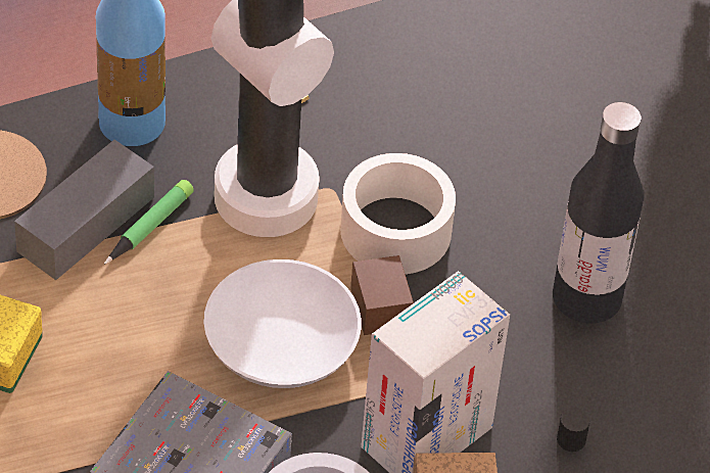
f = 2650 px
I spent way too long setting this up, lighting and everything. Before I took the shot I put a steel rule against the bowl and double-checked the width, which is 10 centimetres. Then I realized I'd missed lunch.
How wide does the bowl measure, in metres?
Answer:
0.1 m
